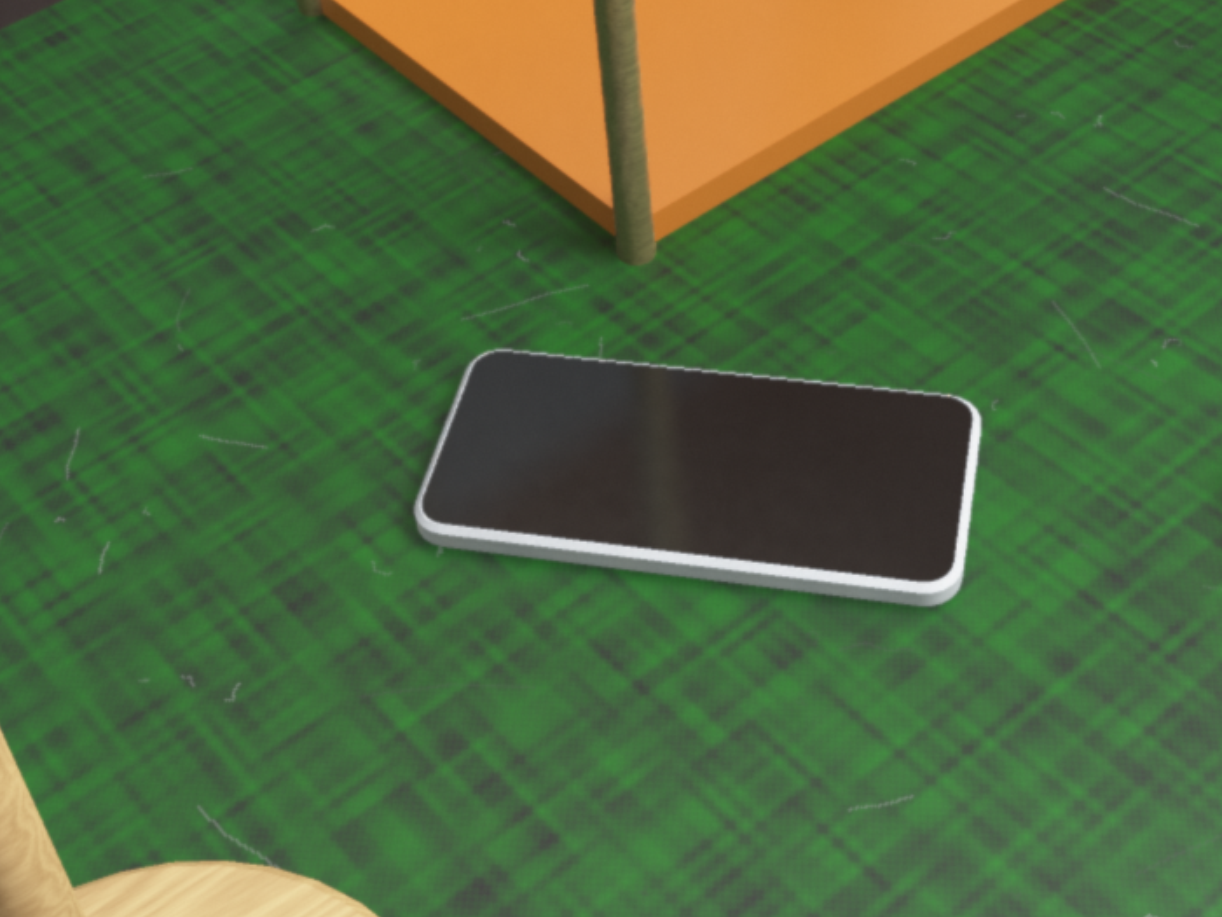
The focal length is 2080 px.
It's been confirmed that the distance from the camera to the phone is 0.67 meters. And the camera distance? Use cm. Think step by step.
Distance from the camera ~ 67.0 cm (from the question)
So the depth is 67.0 cm.
